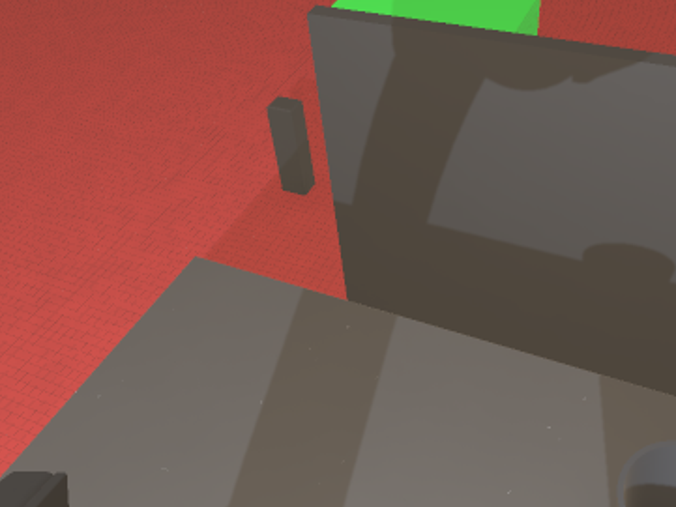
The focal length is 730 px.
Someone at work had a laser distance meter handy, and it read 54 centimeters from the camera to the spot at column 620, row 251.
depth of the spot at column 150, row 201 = 144.5 centimeters
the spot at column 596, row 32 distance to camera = 176.1 centimeters
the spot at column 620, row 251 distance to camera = 54 centimeters
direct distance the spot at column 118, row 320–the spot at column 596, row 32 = 131.7 centimeters
